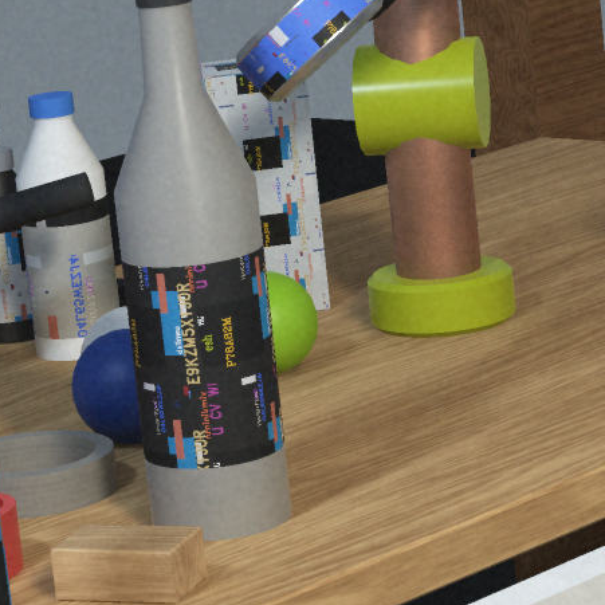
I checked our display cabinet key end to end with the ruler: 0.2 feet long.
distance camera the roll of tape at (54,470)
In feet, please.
5.9
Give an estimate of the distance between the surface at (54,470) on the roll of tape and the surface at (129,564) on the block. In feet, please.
0.6
